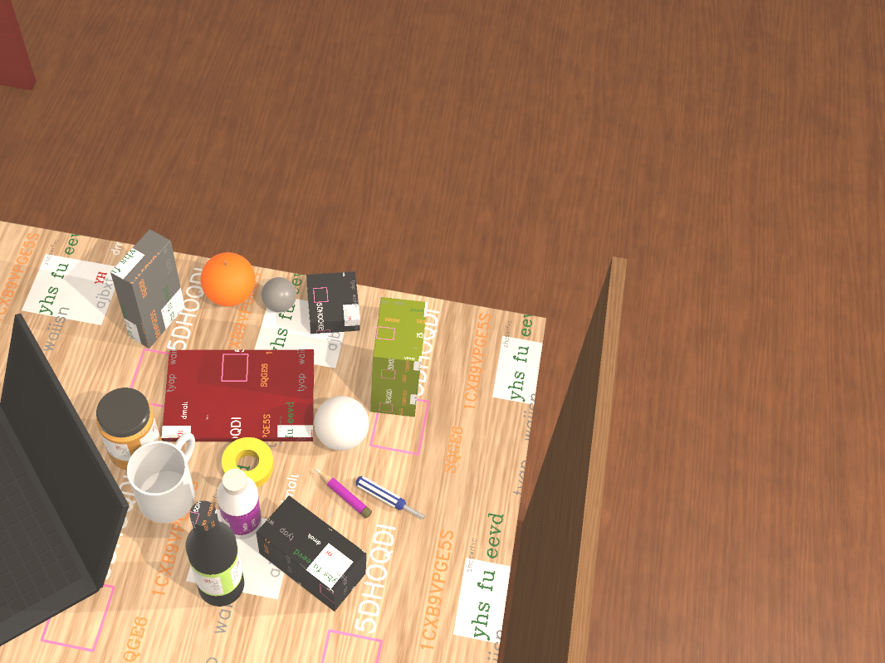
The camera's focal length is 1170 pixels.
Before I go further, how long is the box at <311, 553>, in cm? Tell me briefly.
Along its longest axis, the box at <311, 553> measures 14cm.
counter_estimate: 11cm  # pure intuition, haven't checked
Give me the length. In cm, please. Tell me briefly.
The span of the box at <311, 553> along its longest direction is 14cm.
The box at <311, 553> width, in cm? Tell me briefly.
The box at <311, 553> has a width of 9cm.
